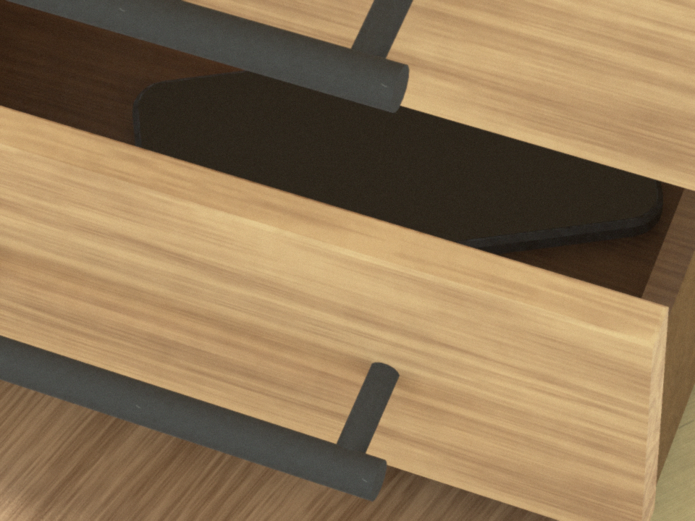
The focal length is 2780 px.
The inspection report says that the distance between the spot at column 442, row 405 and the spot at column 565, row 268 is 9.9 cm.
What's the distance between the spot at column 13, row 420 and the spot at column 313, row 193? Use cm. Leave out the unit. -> 12.2
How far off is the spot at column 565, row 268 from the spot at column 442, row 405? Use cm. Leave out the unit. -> 9.9
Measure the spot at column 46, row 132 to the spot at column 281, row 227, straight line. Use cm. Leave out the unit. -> 7.5
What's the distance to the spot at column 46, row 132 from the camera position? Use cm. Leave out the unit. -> 78.8
